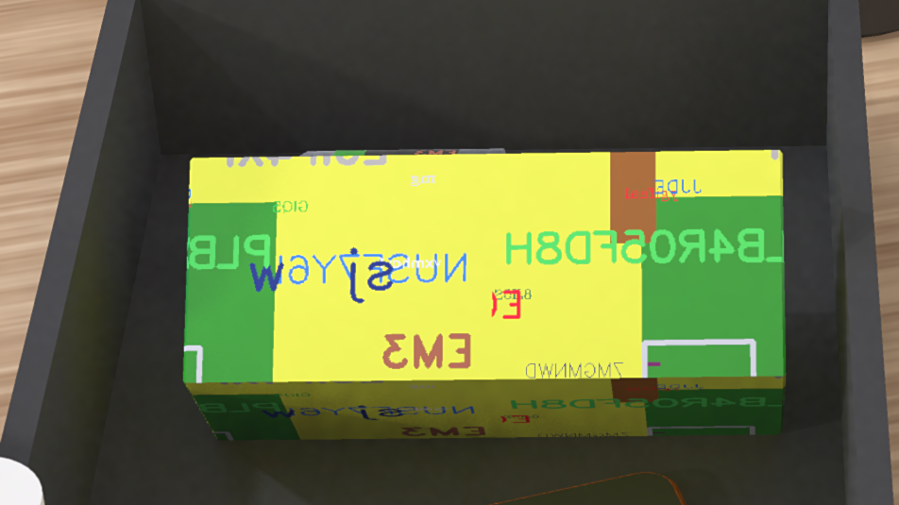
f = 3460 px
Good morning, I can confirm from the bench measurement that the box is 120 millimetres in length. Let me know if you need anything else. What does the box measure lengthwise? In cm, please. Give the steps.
Physical size = 12.0 cm, as given
Answer: 12.0 cm
